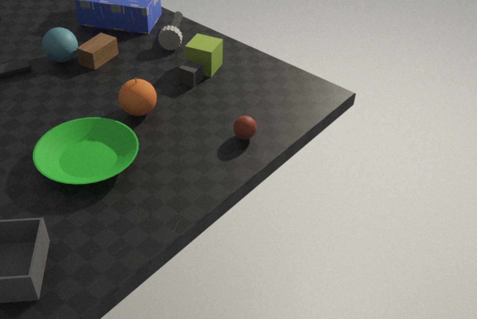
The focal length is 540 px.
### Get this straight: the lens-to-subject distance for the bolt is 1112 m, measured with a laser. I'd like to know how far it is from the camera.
I think there's been a mix-up: it looks like 1112 mm, not 1112 m.

